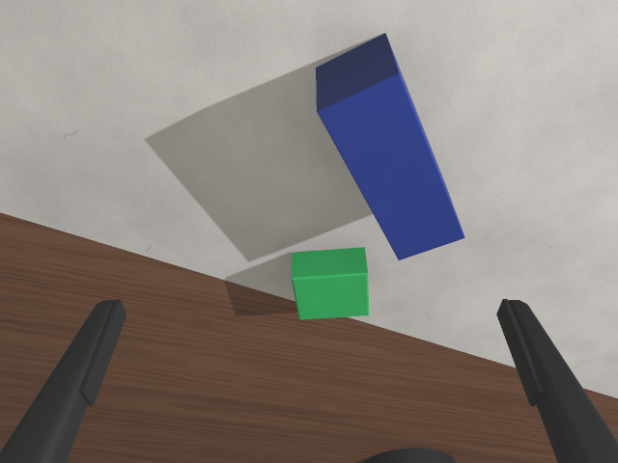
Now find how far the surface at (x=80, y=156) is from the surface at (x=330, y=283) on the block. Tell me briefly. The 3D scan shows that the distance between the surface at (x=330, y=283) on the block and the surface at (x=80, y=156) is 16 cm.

It's 16 cm.

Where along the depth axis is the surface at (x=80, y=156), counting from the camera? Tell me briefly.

The camera is 25.9 cm from the surface at (x=80, y=156).

